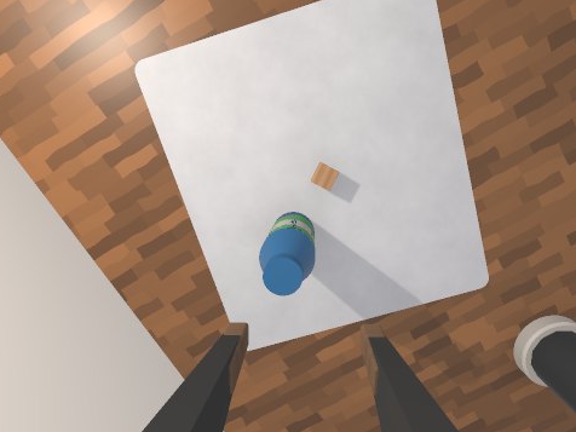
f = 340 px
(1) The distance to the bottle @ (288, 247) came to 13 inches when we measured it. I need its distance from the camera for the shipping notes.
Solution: 13 inches
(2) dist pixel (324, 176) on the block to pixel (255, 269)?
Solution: 6.7 inches
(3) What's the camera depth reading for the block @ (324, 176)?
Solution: 17.2 inches
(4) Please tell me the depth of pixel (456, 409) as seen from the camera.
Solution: 20.2 inches
